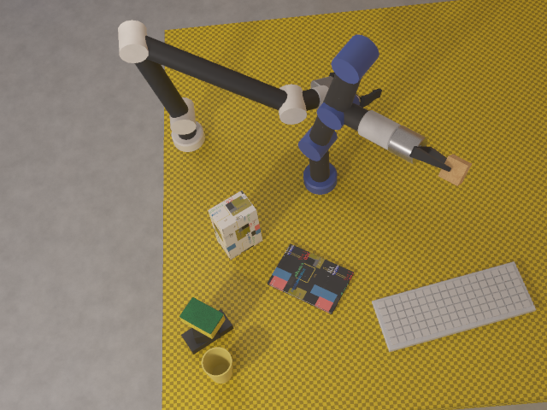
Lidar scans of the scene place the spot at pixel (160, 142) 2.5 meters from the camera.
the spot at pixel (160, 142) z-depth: 2.5 meters
